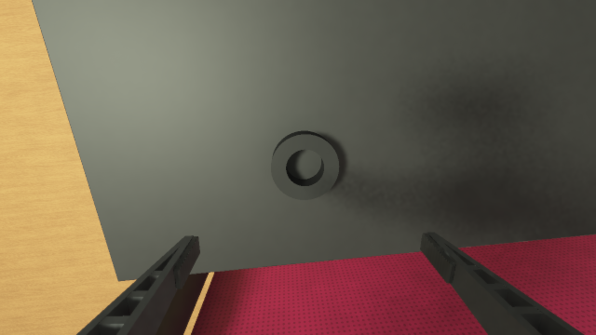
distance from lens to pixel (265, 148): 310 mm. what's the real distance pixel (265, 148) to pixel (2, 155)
Straight line: 1879 mm.
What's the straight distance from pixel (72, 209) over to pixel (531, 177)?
I get 1958 mm.
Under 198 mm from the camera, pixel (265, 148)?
No.
